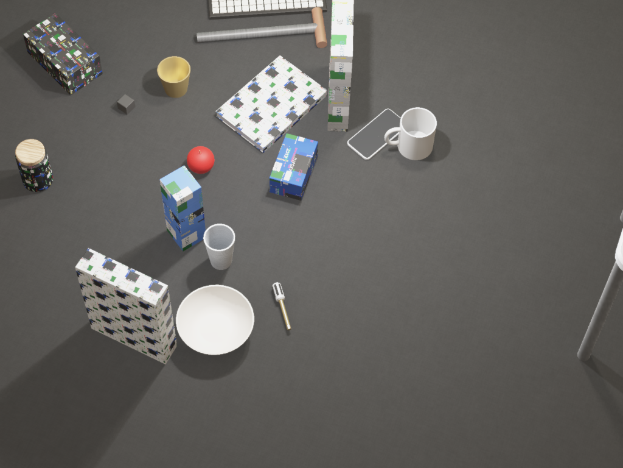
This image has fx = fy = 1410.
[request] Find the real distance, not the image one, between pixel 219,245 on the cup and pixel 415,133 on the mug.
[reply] around 0.57 m
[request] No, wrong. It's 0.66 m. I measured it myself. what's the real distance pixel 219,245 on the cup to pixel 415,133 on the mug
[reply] 0.66 m
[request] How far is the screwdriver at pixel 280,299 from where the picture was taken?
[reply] around 3.68 m
